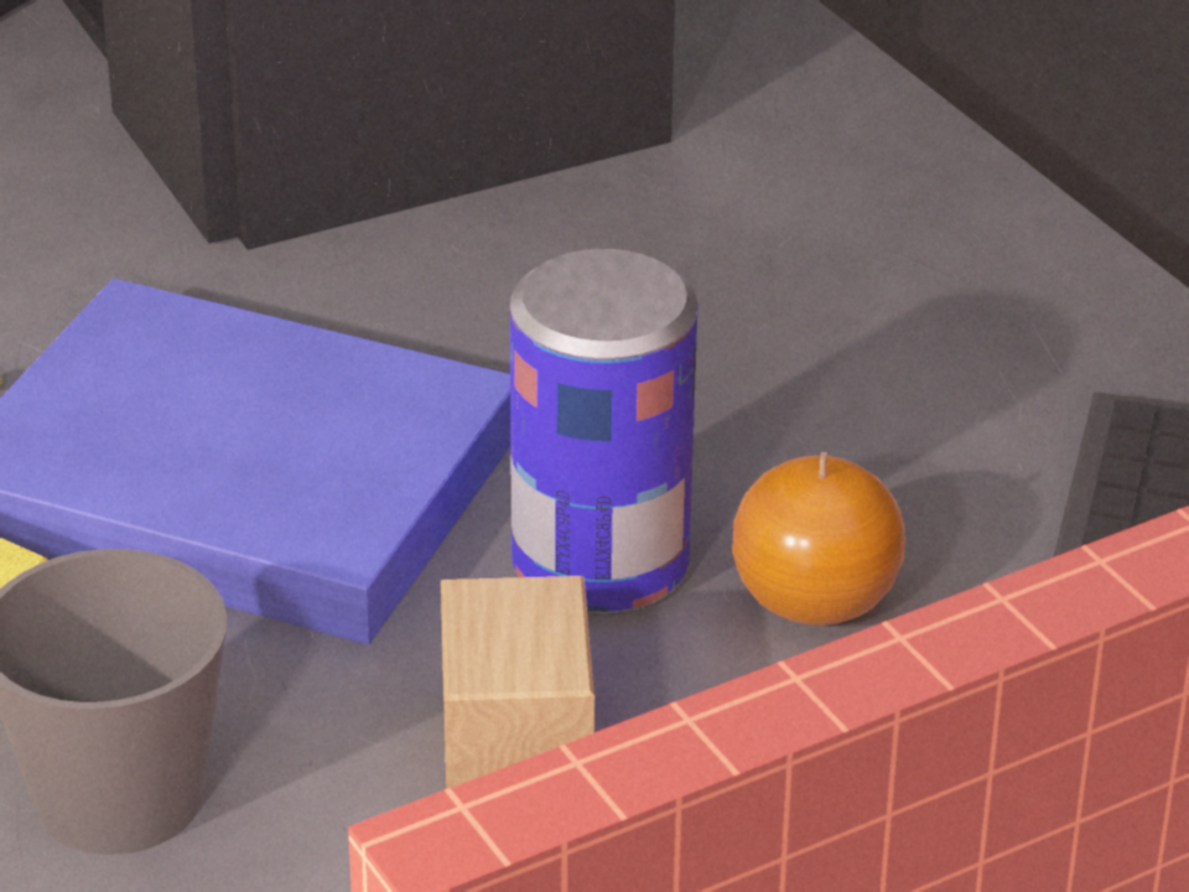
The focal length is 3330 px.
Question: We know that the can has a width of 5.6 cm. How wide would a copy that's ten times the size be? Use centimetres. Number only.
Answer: 56

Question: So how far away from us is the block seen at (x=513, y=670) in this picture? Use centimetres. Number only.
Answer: 96

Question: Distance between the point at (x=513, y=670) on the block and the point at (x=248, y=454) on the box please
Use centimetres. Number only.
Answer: 16.2

